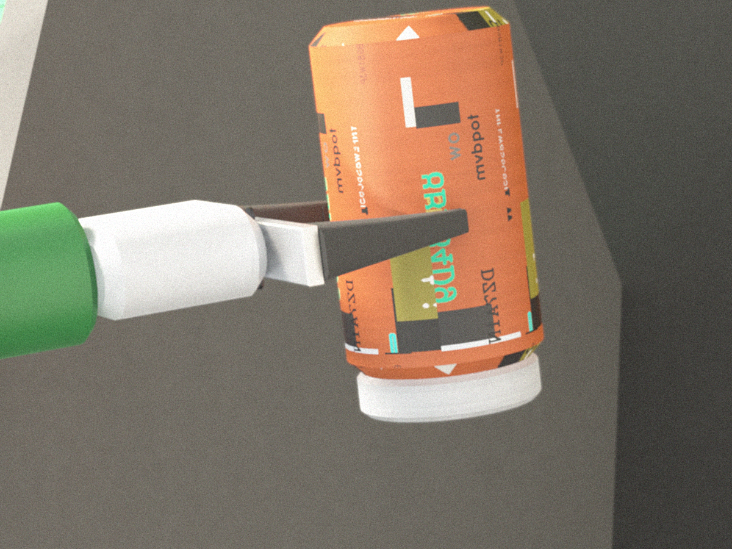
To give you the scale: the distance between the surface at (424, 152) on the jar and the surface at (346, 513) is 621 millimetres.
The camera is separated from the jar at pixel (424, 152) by 992 millimetres.
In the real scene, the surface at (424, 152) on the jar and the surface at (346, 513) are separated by 621 millimetres, point to point.
